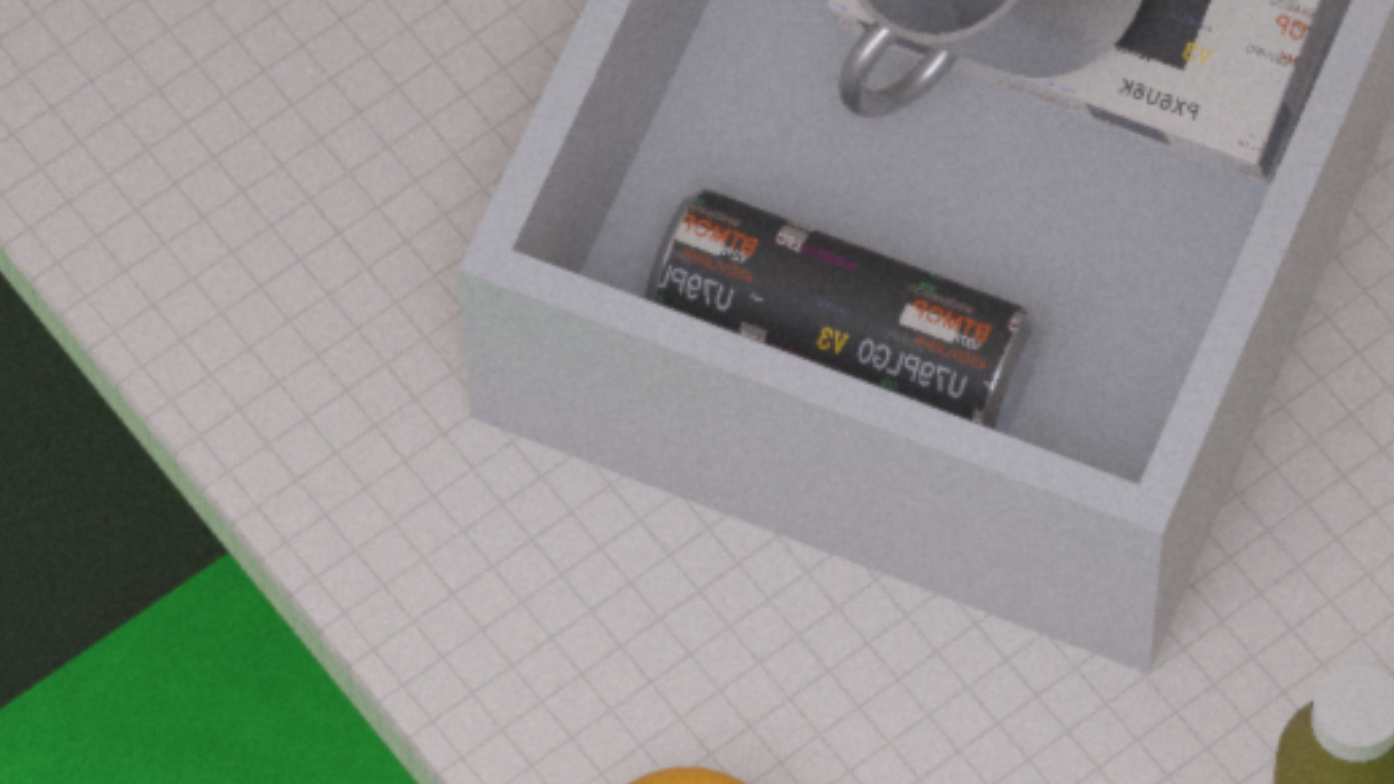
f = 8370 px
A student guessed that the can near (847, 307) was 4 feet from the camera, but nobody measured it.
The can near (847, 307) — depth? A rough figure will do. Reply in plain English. 10 feet from the camera.
